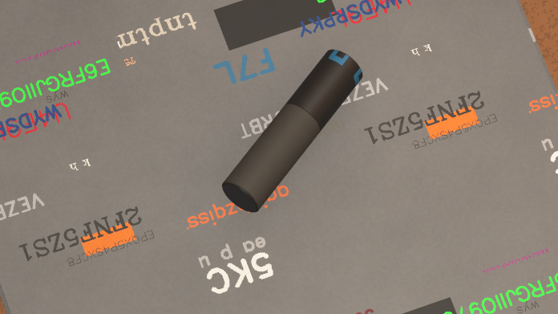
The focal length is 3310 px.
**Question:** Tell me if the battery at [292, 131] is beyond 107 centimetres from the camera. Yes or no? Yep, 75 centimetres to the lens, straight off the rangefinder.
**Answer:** no

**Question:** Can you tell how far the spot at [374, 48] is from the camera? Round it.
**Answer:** 77 centimetres

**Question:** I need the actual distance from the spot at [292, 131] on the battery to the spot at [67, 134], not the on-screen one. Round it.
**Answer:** 5 centimetres

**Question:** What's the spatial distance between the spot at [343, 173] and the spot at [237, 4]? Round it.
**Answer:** 5 centimetres

